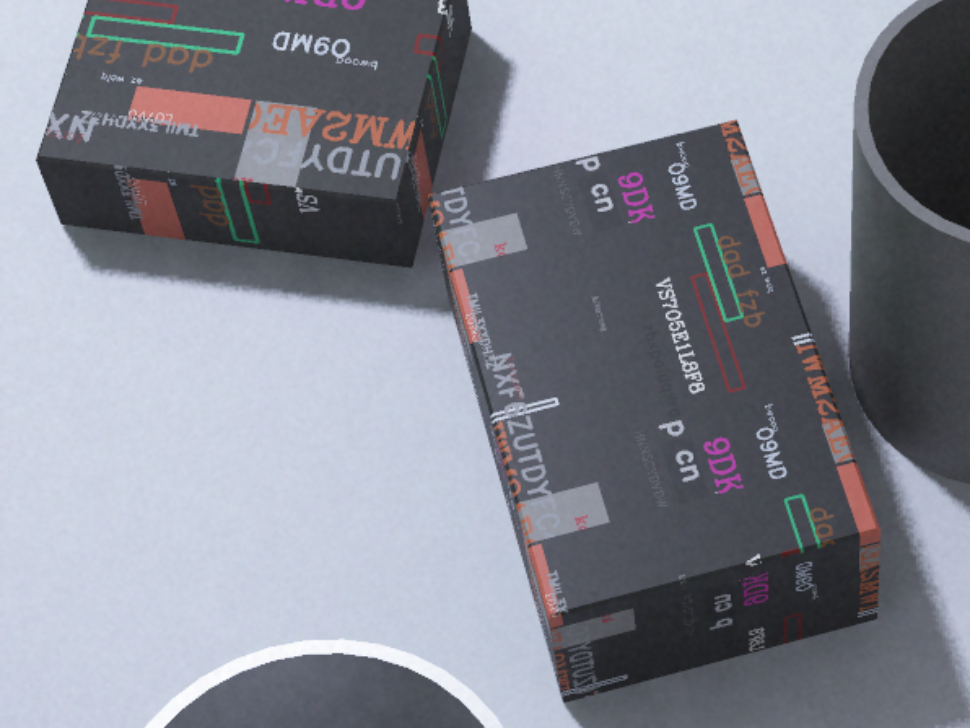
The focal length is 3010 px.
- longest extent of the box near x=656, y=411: 12cm
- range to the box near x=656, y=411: 67cm
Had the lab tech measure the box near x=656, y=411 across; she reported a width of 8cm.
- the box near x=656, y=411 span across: 8cm
